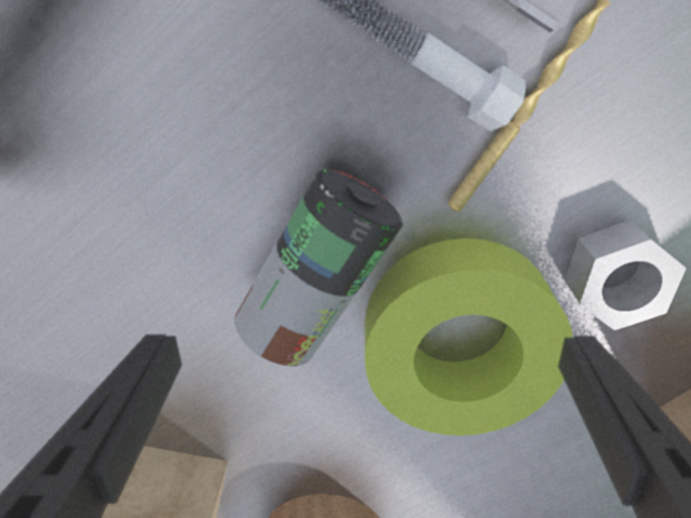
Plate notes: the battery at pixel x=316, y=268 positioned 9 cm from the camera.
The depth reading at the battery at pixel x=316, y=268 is 9 cm.
